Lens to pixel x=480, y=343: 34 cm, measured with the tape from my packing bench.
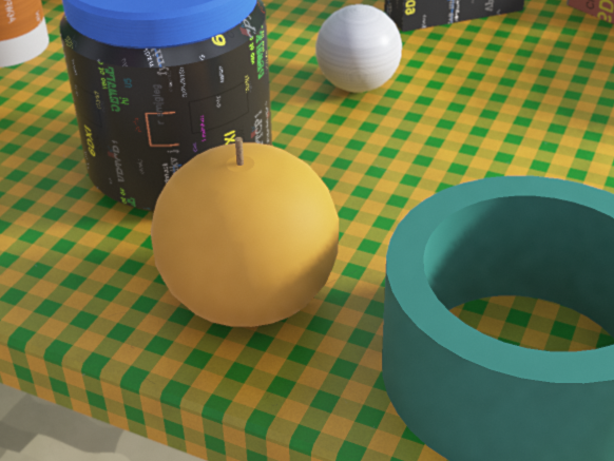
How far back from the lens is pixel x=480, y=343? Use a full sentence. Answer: Relative to the camera, pixel x=480, y=343 sits at a depth of 34 cm.
